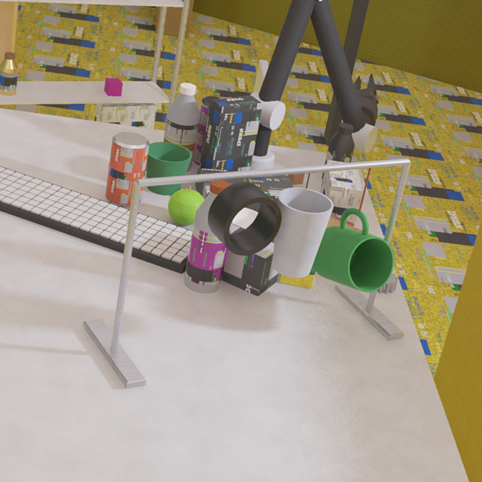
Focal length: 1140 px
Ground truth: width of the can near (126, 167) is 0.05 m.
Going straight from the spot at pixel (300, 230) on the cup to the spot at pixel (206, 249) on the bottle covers 0.18 m.
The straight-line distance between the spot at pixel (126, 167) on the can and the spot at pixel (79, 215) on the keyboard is 0.1 m.
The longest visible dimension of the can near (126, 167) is 0.1 m.
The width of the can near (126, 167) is 0.05 m.
